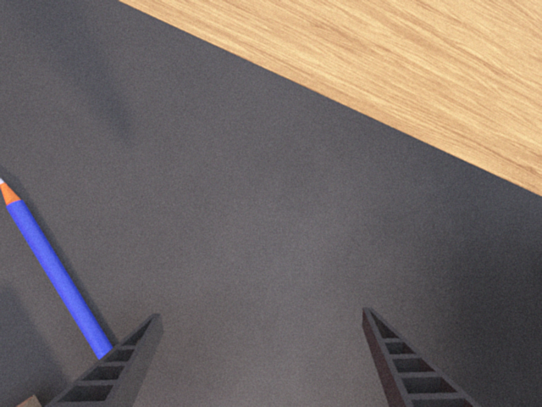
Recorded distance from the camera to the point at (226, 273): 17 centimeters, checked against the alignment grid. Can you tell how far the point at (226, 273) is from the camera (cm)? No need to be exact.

17 centimeters

